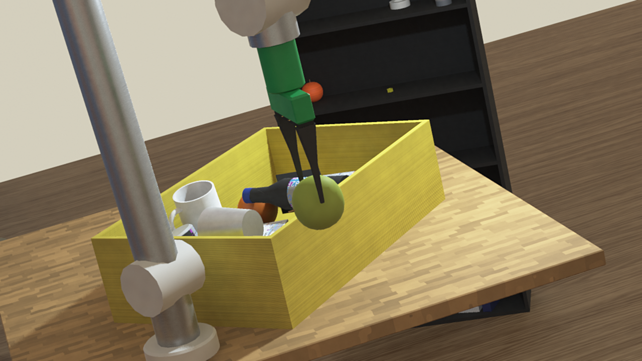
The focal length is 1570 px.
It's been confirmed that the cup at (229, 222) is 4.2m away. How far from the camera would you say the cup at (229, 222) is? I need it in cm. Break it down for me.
Depth ≈ 420.0 cm (given)
There's nothing to calculate: the depth is 420.0 cm.
